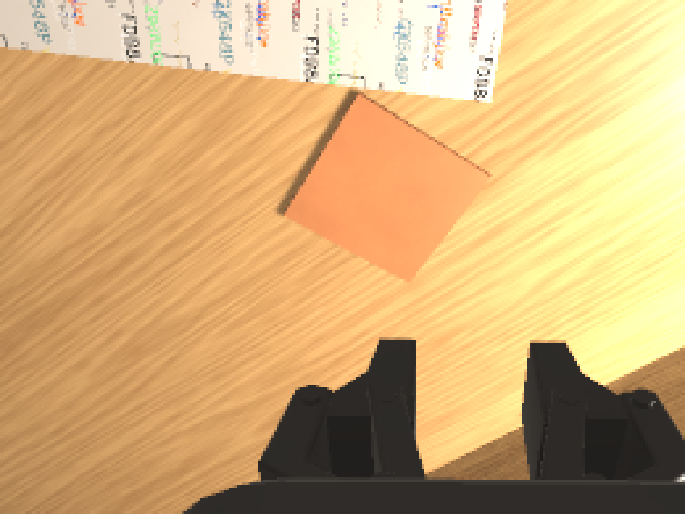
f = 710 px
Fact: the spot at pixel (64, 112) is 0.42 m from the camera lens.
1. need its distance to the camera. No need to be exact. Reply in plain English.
The depth is 0.42 m.
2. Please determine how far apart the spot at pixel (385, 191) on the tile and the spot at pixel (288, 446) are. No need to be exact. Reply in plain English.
I get 0.3 m.
